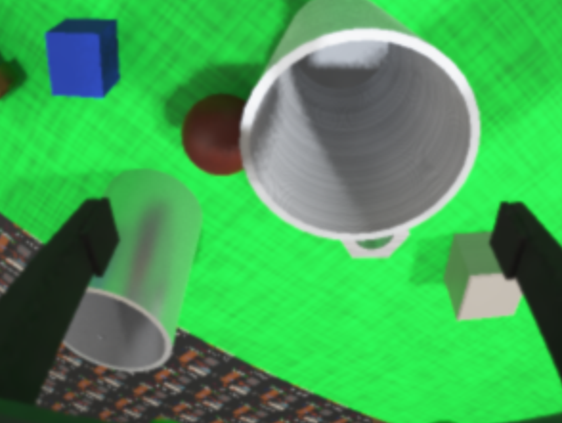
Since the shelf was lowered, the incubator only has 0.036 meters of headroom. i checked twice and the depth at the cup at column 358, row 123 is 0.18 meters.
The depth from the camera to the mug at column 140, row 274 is 0.184 meters.
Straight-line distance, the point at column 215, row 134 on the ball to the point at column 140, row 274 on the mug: 0.062 meters.
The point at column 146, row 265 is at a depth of 0.189 meters.
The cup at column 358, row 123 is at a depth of 0.18 meters.
